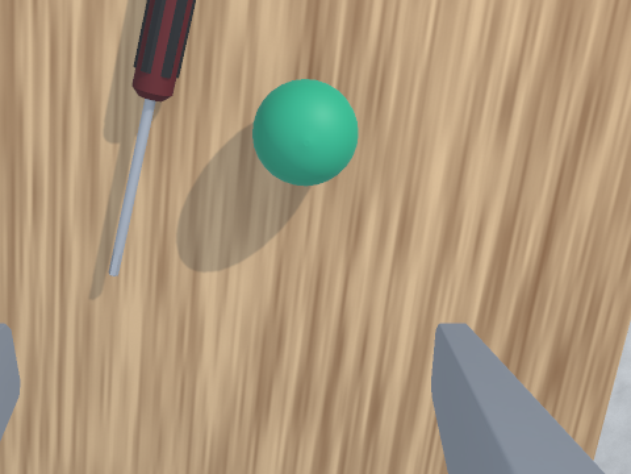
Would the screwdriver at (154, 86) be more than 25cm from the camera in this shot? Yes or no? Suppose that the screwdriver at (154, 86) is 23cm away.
no

